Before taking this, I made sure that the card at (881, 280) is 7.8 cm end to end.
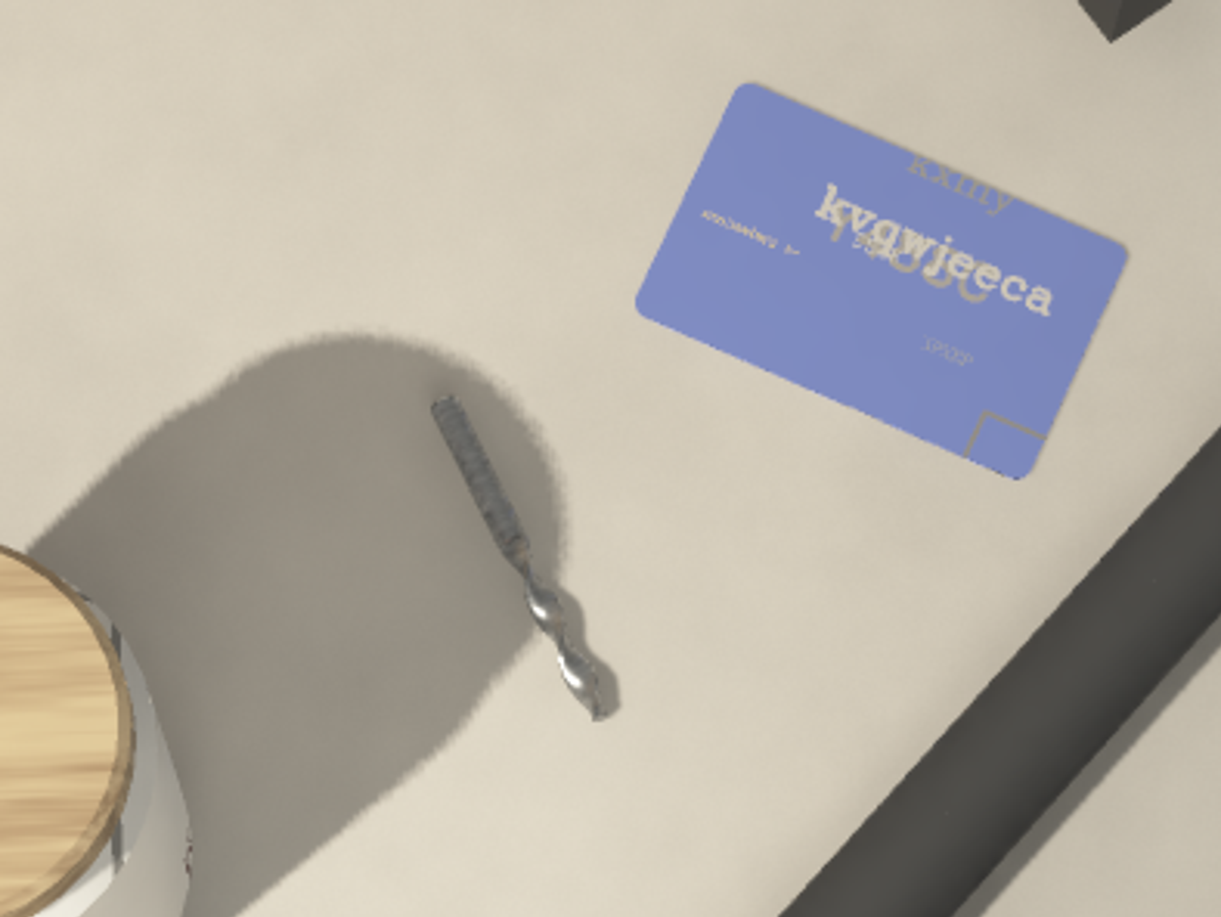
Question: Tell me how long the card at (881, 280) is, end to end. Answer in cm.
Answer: 7.8 cm

